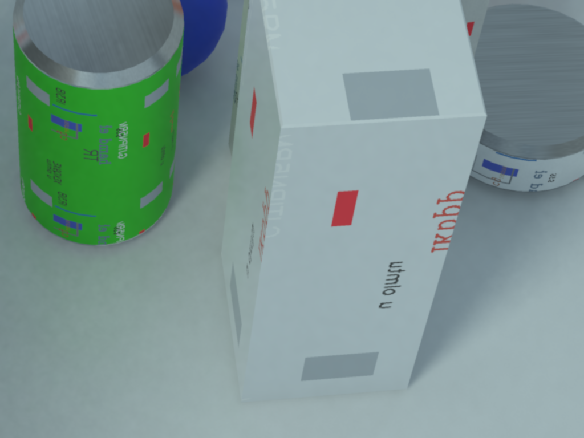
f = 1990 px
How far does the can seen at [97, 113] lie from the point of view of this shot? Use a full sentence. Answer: The z-distance from the camera to the can seen at [97, 113] is 76.8 centimetres.
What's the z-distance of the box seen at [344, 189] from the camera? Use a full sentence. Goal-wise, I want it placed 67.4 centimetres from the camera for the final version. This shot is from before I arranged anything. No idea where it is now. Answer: The range from the camera to the box seen at [344, 189] is 69.1 centimetres.
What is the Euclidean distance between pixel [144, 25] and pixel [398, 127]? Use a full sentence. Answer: The segment joining pixel [144, 25] and pixel [398, 127] has a length of 14.5 centimetres.
